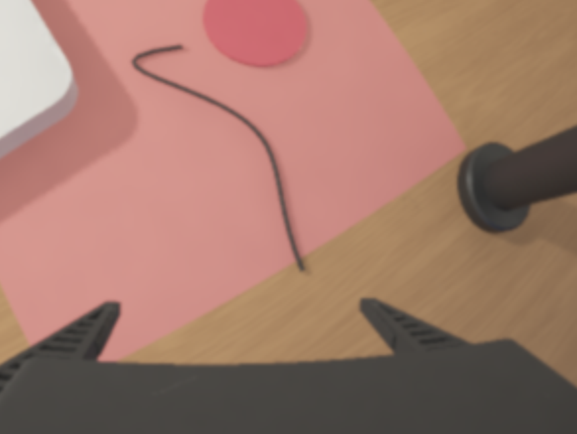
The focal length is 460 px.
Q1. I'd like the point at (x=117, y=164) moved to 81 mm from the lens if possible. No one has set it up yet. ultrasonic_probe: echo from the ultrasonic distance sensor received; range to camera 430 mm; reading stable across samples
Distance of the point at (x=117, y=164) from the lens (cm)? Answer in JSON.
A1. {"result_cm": 35.7}

